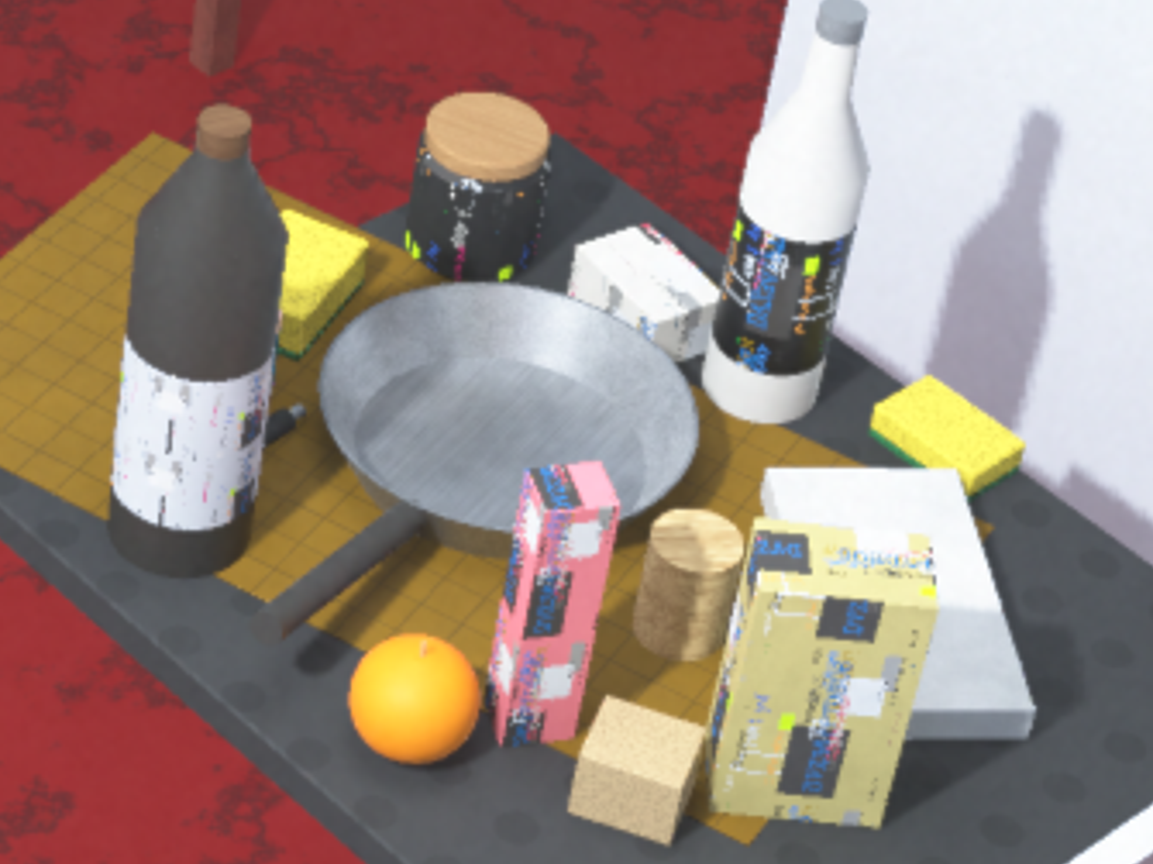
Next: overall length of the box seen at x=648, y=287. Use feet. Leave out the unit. 0.3
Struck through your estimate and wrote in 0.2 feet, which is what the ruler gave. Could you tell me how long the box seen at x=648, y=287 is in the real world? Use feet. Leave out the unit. 0.2
